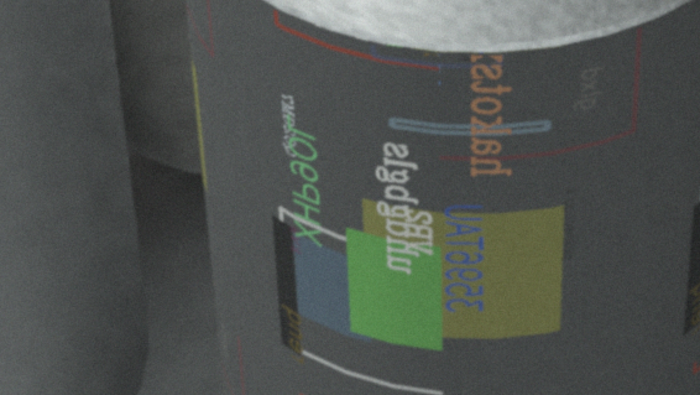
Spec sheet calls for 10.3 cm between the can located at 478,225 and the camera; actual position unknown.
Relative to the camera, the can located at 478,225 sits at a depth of 27.9 cm.
